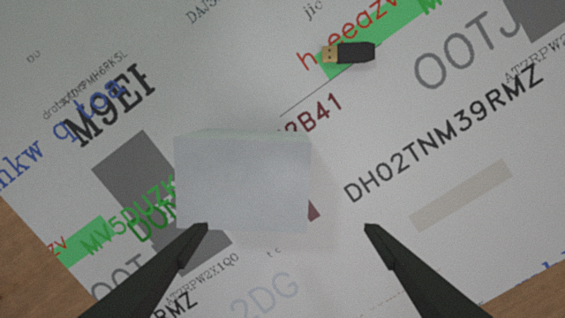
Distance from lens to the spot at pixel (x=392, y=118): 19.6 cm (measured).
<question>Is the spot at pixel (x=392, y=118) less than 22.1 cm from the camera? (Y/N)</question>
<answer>Y</answer>
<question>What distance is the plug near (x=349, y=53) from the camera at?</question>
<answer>18.1 cm</answer>
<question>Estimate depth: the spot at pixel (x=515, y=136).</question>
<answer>19.6 cm</answer>
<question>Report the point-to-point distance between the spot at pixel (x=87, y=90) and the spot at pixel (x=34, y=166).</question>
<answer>7.2 cm</answer>
